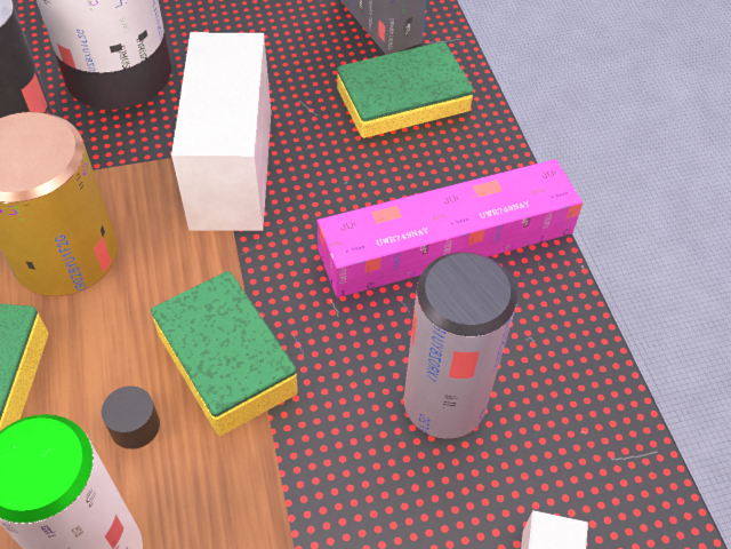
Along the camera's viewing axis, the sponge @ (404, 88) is 711 mm out.
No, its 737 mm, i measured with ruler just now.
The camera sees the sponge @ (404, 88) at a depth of 737 mm.
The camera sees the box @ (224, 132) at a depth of 623 mm.
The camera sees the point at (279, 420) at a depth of 593 mm.
